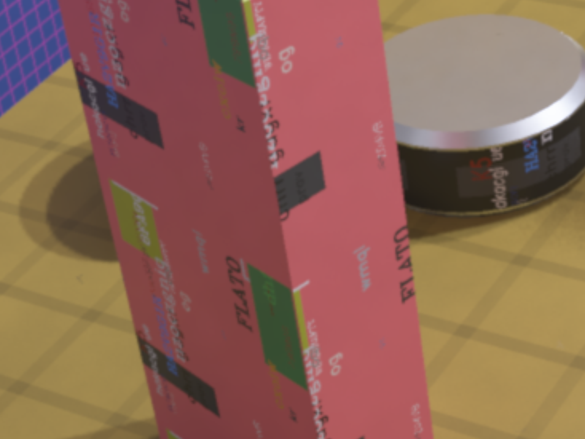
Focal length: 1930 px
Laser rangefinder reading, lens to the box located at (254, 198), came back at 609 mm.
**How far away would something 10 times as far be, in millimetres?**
6090 mm.

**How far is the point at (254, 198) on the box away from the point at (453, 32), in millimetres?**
329 mm.

